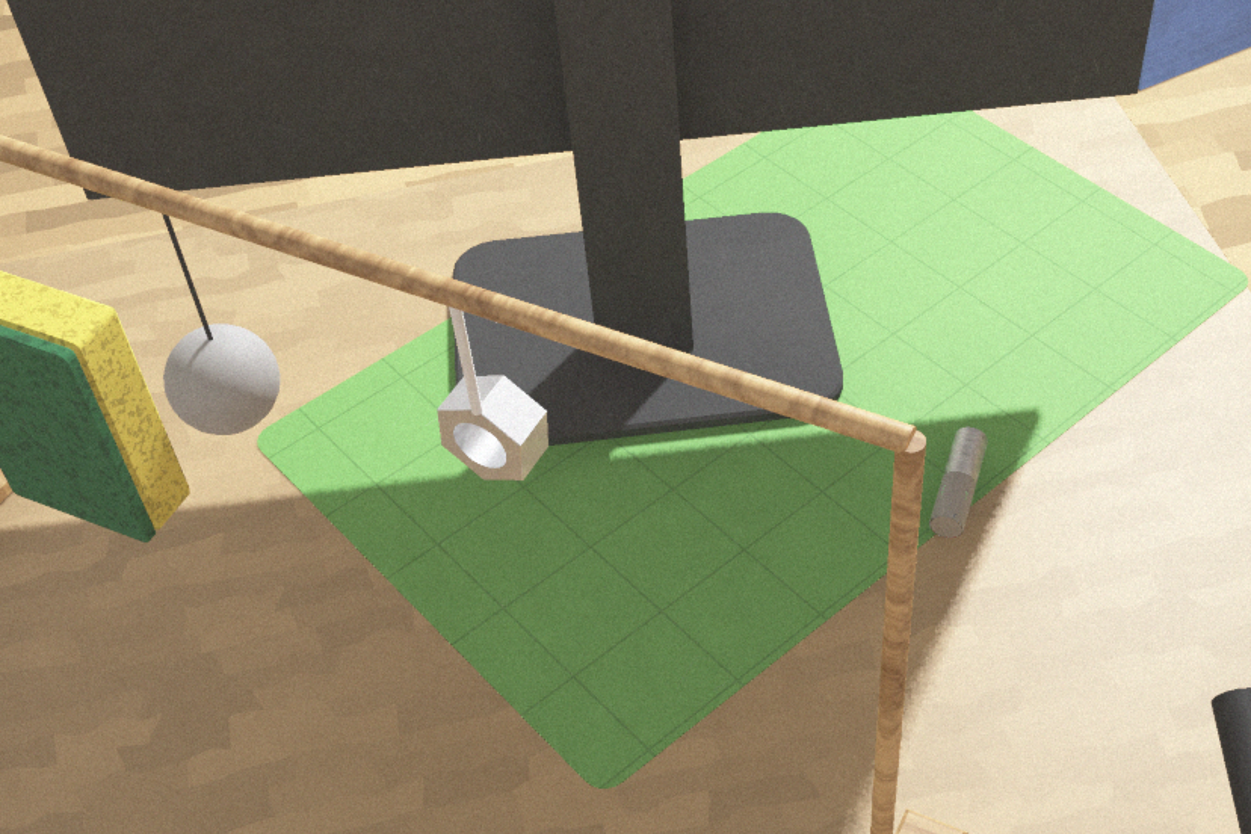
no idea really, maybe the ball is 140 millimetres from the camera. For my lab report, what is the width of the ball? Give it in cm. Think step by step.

Distance from the camera ~ 59.0 cm
Opposite edges: (163, 379), (278, 379)
Span in pixels = 278 - 163 = 115 px
Focal length ~ 1680 px
True span = distance from the camera * span in pixels / focal length = 59.0 * 115 / 1680 = 4.0 cm
